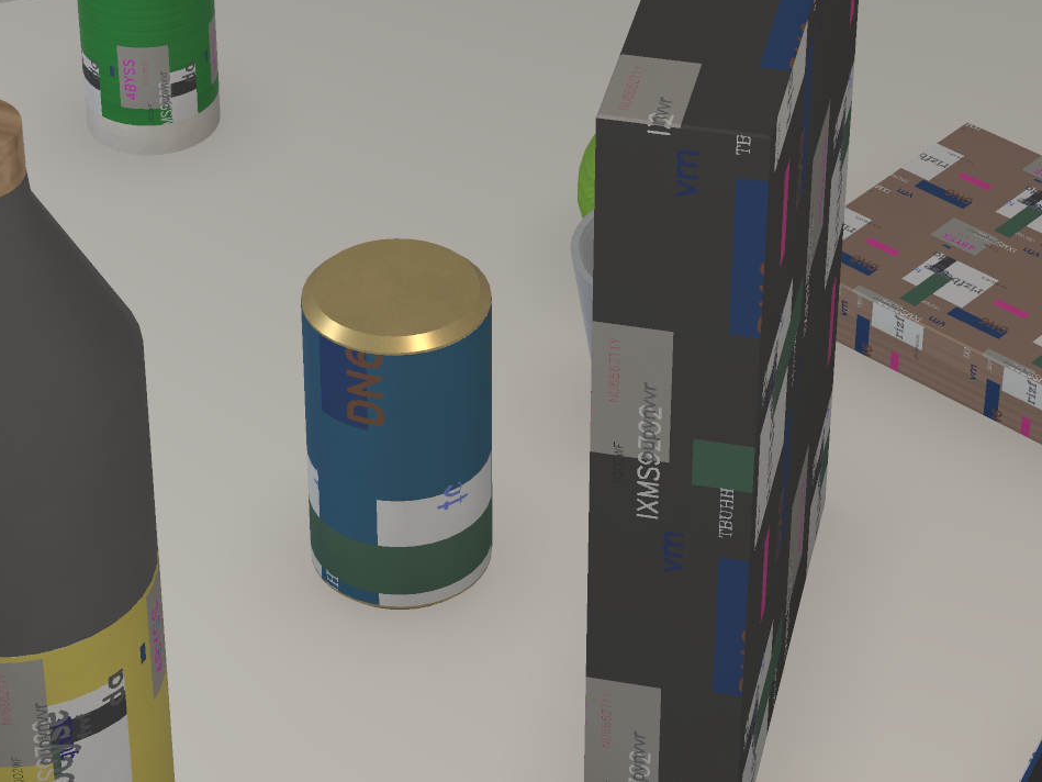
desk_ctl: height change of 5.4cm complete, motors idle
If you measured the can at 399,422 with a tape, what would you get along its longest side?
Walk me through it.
Distance from the camera ≈ 129.5 cm
Edge pixels: (396, 238), (396, 609)
Size in the image = 609 − 238 = 371 px
Focal length ≈ 3660 px
Physical size = distance from the camera × size in the image ÷ focal length = 129.5 × 371 ÷ 3660 = 13.1 cm
